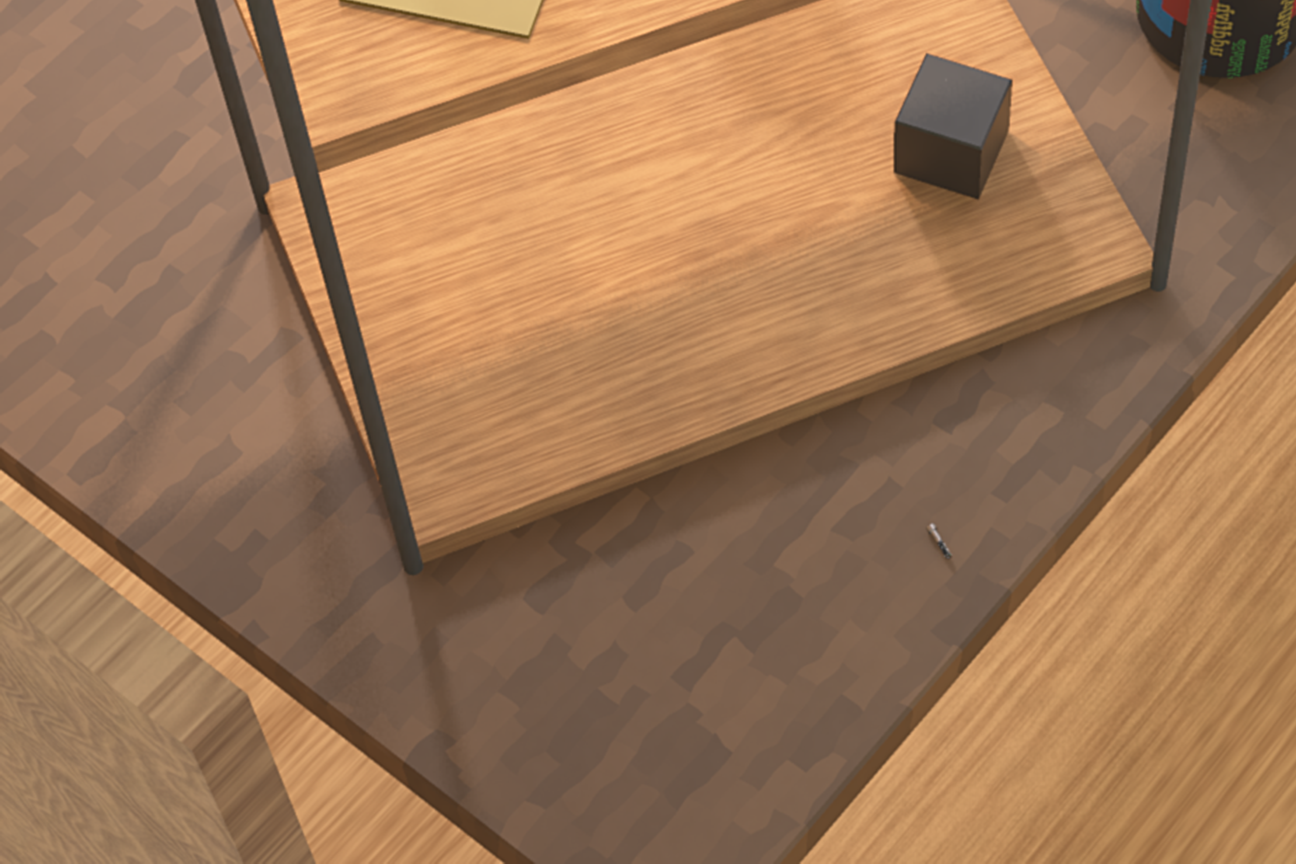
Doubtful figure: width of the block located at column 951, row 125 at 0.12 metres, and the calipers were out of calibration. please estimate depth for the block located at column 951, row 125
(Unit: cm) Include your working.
True span ~ 5.3 cm
Edge pixels: (901, 109), (1004, 142)
Apparent span = sqrt((1004 - 901)**2 + (142 - 109)**2) = 108 px
Focal length ~ 3080 px
Depth = focal length * true span / apparent span = 3080 * 5.3 / 108 = 151.1 cm
